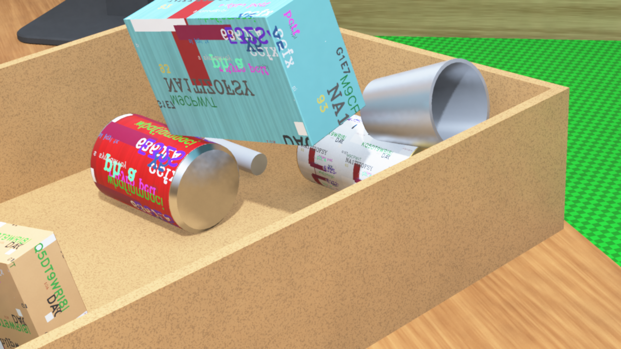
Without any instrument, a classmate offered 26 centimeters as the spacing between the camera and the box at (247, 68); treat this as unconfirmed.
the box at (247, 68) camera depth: 95 centimeters
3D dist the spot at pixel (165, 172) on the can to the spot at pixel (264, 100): 12 centimeters
